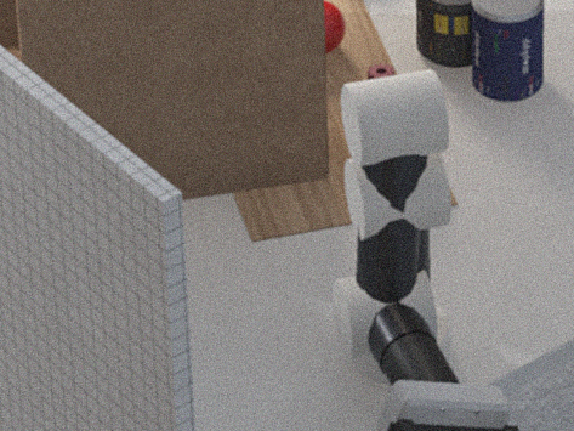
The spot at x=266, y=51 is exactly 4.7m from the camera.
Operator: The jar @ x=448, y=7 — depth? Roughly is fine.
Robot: 4.9m
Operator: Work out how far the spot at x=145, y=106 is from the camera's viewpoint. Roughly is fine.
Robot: 4.7m
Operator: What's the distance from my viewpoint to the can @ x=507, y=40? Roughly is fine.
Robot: 4.9m
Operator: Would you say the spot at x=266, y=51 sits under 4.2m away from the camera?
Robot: no
